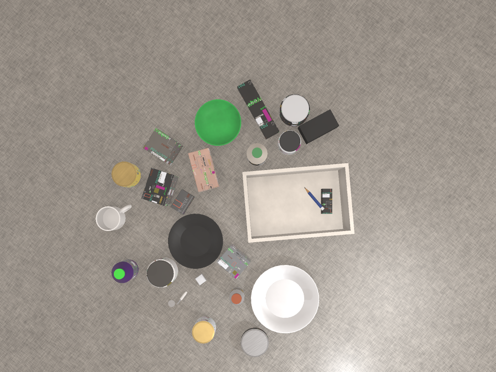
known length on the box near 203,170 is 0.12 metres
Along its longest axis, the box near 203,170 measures 0.12 metres.
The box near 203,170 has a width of 0.06 metres.
